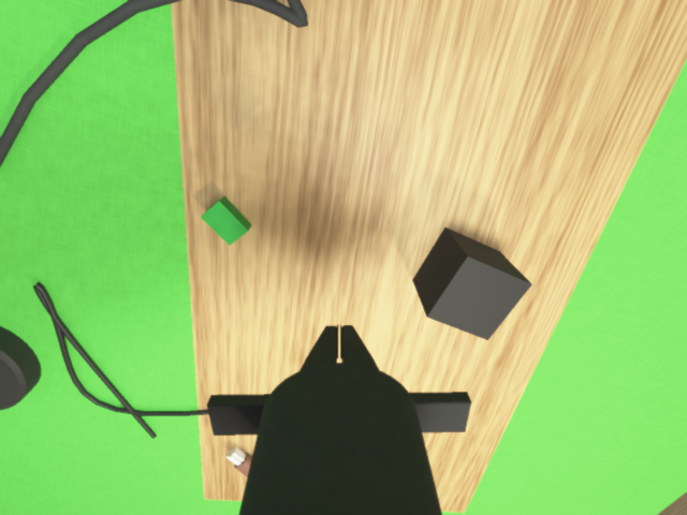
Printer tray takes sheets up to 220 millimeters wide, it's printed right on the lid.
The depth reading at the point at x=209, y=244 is 270 millimeters.
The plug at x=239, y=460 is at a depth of 368 millimeters.
